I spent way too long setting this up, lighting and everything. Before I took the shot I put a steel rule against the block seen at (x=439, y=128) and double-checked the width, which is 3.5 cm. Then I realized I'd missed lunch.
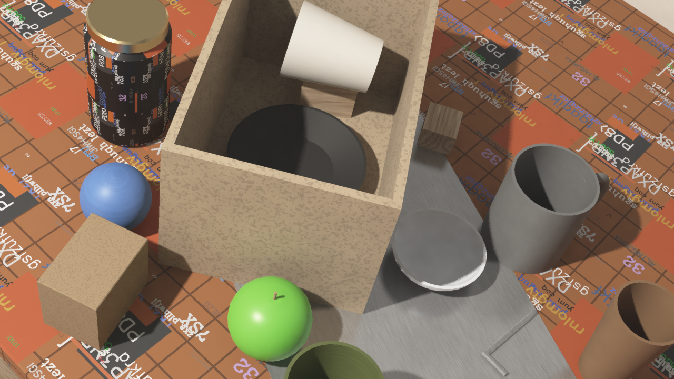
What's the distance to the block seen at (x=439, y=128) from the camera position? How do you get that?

Physical span ≈ 3.5 cm (your figure)
Opposite edges: (423, 123), (457, 134)
Apparent span = sqrt((457 - 423)^2 + (134 - 123)^2) = 36 px
Focal length ≈ 930 px
Distance from the camera = focal length * physical span / apparent span = 930 * 3.5 / 36 = 90.4 cm
